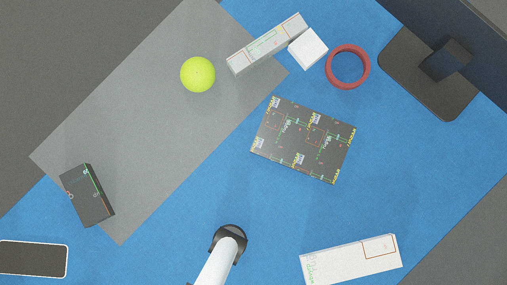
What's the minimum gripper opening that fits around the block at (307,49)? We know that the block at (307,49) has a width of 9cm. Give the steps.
Real size ≈ 9.0 cm (as stated)
No estimate is needed, so the answer is 9.0 cm.
